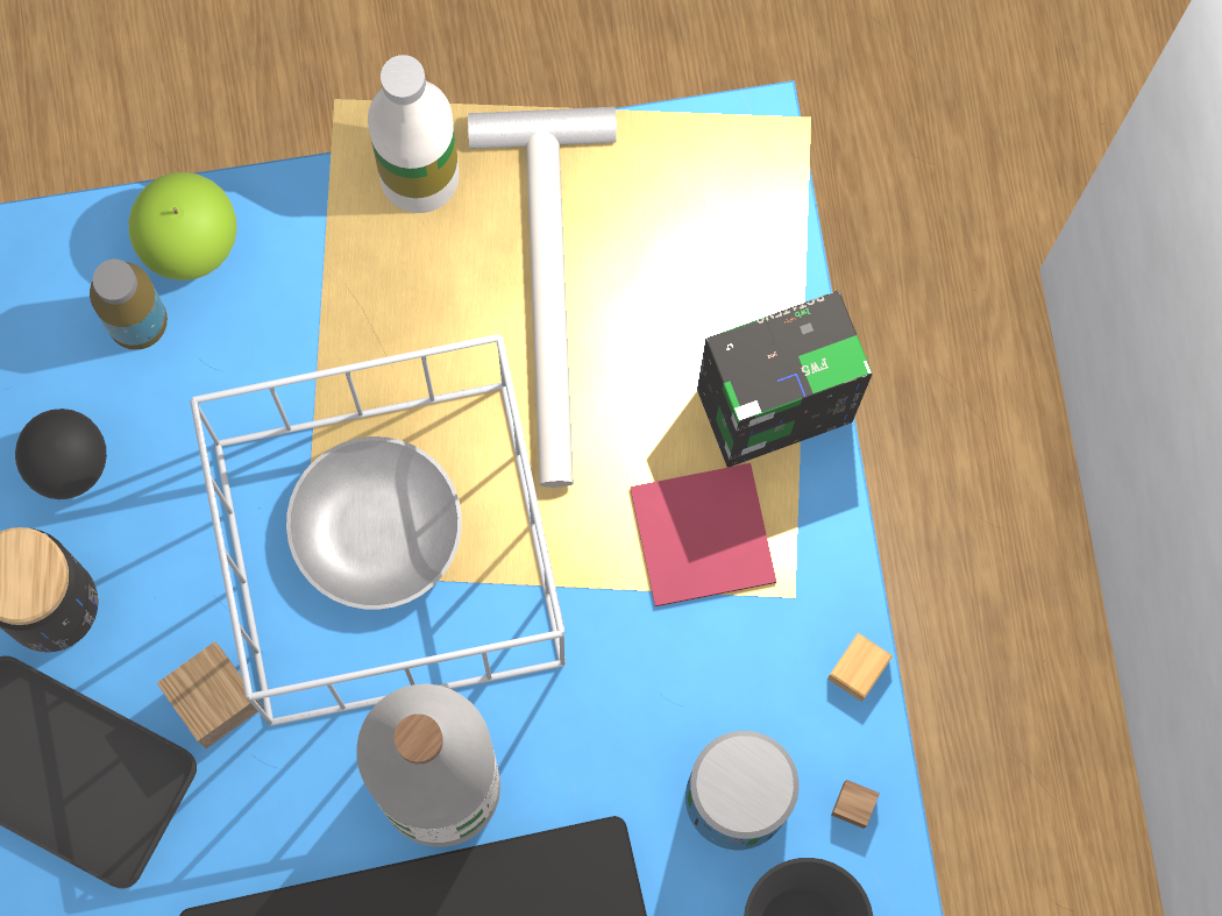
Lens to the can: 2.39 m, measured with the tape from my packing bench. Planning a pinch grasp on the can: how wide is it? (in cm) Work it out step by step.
Distance = 239.0 cm (given)
Edge pixels: (691, 770), (792, 810)
Size in the image = √((792 − 691)² + (810 − 770)²) = 109 px
Focal length ≈ 3080 px
True size = distance × size in the image ÷ focal length = 239.0 × 109 ÷ 3080 = 8.5 cm
